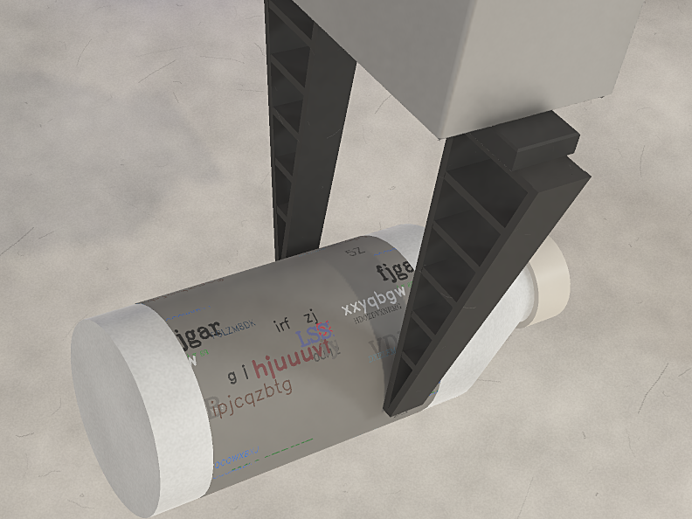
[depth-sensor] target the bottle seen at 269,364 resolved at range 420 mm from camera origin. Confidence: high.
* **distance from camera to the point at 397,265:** 458 mm
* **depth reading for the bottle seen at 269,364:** 420 mm
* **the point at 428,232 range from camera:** 395 mm
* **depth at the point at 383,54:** 349 mm
